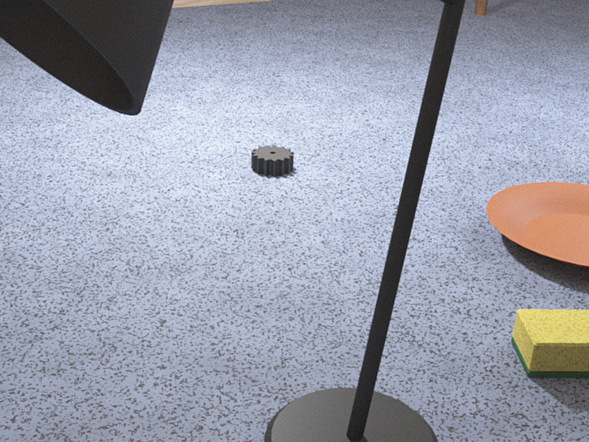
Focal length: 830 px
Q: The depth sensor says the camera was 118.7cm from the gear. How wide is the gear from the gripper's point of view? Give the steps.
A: Depth = 118.7 cm (from the question)
Edge pixels: (251, 161), (293, 161)
Size in pixels = 293 − 251 = 42 px
Actual size = depth × size in pixels ÷ focal length = 118.7 × 42 ÷ 830 = 6.0 cm
